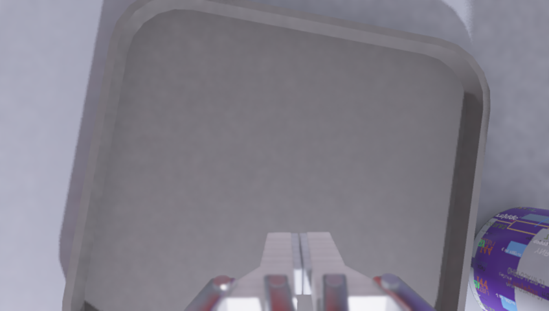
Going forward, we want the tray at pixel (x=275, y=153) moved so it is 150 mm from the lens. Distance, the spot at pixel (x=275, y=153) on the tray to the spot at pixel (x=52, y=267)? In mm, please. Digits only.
140
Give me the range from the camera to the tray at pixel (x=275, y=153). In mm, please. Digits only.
205
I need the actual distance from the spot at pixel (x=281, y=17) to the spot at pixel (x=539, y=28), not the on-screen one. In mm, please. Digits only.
169
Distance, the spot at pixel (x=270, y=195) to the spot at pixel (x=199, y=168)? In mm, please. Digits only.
43
